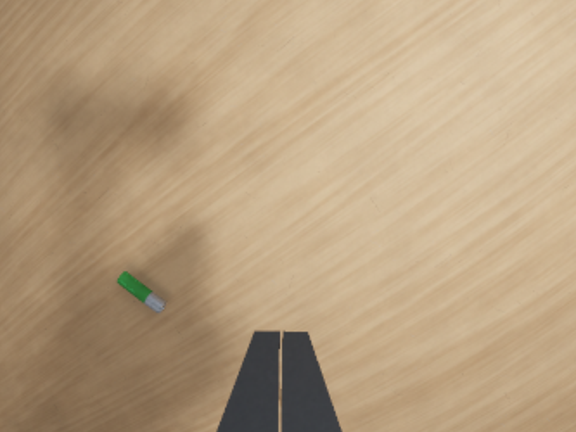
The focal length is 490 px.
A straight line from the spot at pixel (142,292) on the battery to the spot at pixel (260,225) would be 13cm long.
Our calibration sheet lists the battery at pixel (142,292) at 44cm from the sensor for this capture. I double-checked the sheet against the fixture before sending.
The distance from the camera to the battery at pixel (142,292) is 44cm.
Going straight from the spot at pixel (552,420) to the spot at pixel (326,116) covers 36cm.
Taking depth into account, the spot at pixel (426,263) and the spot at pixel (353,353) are 10.4cm apart.
